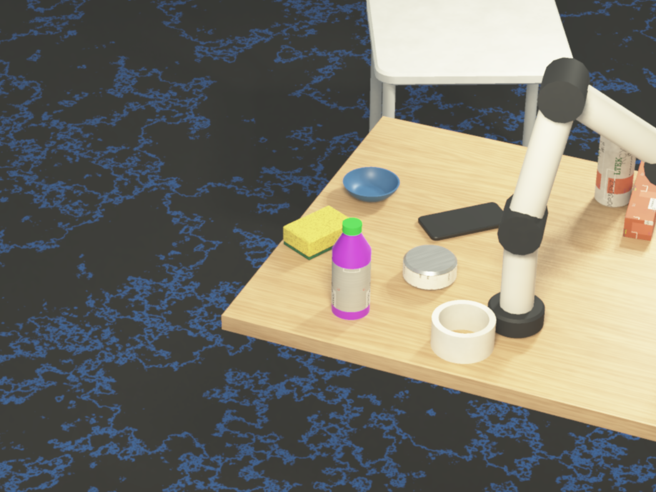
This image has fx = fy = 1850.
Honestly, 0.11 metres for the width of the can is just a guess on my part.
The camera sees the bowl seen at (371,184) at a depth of 3.14 metres.
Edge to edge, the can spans 0.08 metres.
